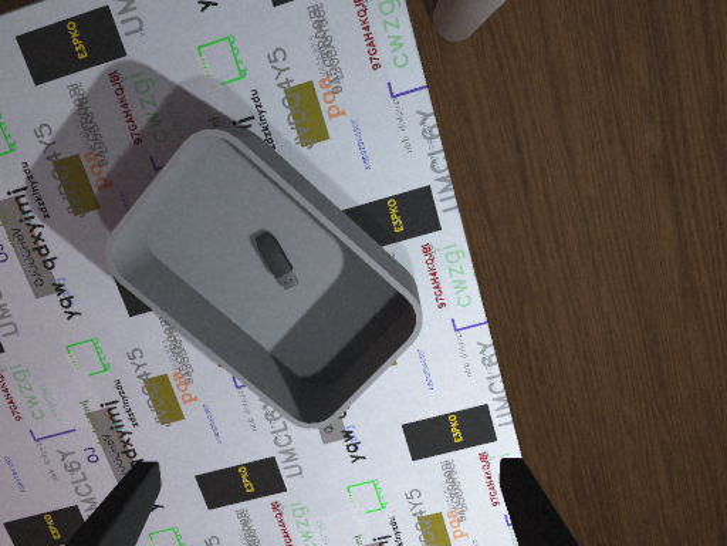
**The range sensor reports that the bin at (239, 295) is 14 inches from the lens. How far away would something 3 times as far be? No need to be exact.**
42 inches

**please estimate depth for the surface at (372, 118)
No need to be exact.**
13 inches

